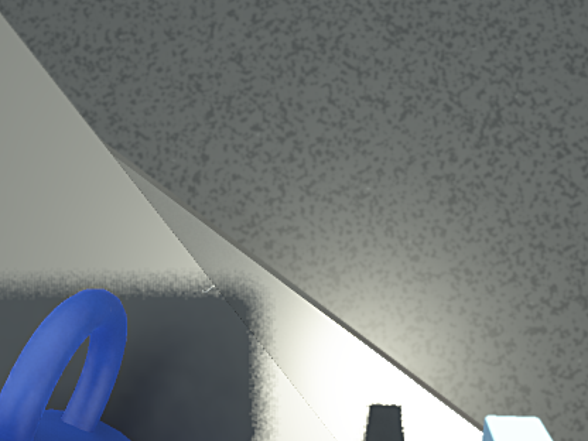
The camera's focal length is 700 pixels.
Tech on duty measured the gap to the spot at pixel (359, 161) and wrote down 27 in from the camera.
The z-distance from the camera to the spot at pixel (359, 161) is 27 in.
